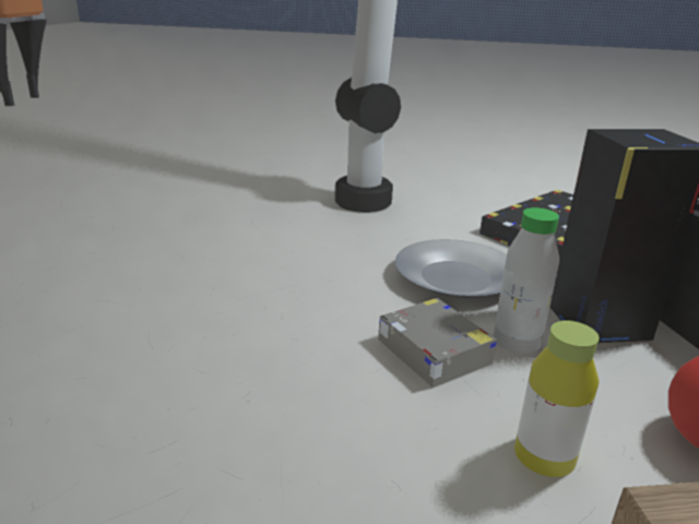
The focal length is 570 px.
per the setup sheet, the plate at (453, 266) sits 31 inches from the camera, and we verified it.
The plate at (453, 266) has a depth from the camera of 31 inches.
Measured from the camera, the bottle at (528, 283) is 22.8 inches away.
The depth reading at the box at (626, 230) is 22.6 inches.
